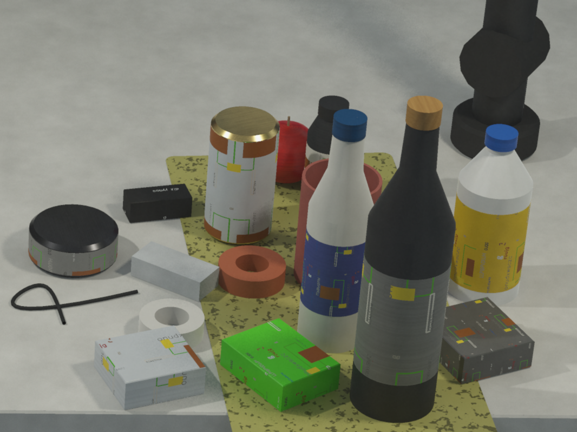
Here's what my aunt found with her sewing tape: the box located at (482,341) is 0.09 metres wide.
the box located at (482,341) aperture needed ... 0.09 metres
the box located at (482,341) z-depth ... 2.91 metres
